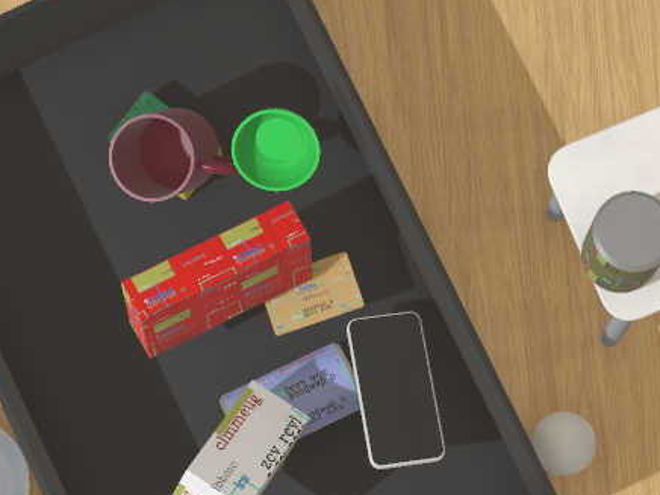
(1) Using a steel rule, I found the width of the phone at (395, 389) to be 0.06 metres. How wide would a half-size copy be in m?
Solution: 0.03 metres
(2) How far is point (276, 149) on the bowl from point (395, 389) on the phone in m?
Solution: 0.22 metres
